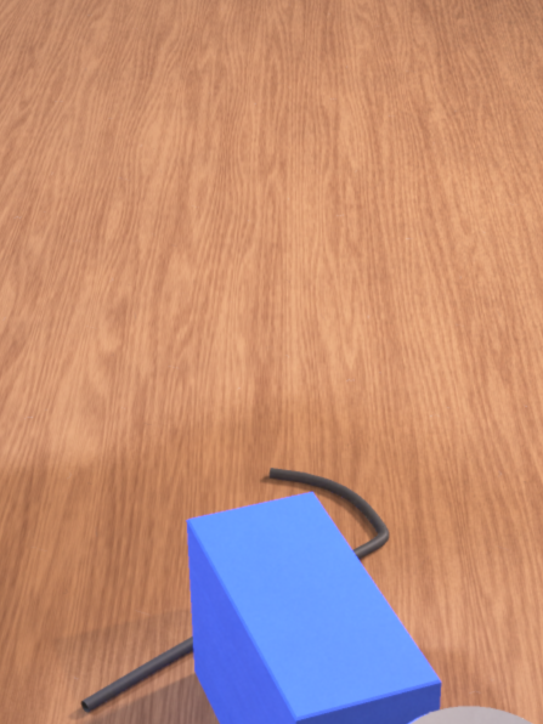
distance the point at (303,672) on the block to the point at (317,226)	62.6 centimeters
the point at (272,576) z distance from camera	67.4 centimeters
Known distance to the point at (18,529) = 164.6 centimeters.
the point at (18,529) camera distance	164.6 centimeters
